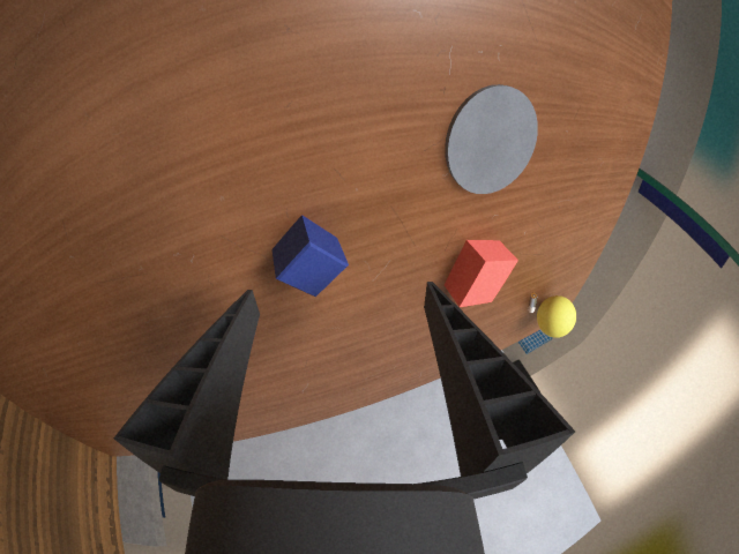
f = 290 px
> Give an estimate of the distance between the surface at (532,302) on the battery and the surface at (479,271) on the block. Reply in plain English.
Close to 8.2 inches.
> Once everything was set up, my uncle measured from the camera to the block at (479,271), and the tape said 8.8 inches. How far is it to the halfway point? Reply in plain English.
That comes to 4.4 inches.
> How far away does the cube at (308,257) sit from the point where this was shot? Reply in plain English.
6.1 inches from the camera.
